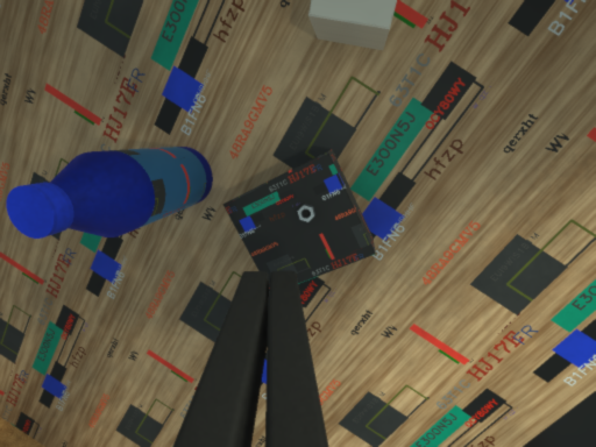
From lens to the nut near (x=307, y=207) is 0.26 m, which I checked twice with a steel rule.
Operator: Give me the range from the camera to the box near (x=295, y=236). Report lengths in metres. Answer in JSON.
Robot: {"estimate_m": 0.276}
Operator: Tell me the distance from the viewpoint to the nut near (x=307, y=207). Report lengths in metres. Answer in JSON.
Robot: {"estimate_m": 0.26}
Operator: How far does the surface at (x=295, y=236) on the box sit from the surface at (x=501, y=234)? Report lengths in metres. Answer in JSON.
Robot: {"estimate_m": 0.191}
